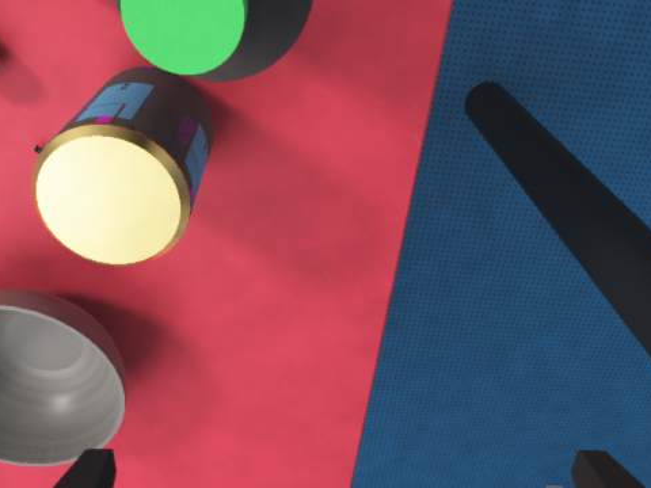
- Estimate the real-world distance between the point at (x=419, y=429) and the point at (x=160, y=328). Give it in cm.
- They're about 147cm apart.
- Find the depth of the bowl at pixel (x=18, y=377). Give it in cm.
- The camera is 46.4cm from the bowl at pixel (x=18, y=377).
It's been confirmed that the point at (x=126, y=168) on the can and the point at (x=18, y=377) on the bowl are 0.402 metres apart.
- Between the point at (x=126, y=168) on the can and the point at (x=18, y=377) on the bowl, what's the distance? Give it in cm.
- That's given as 40.2cm.
